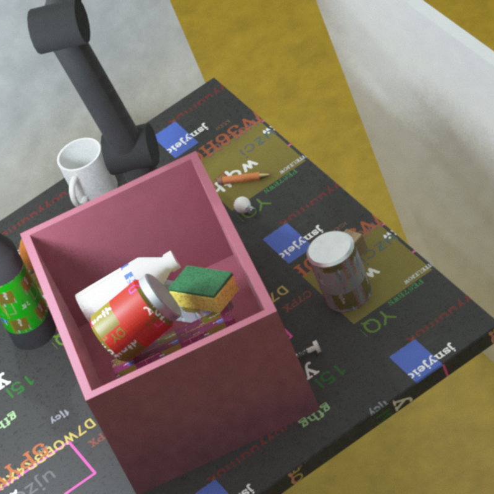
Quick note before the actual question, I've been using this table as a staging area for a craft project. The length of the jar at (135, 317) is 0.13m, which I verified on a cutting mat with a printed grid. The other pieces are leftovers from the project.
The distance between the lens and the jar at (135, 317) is 3.65m.
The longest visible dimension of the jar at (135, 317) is 0.13m.
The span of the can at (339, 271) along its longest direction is 0.13m.
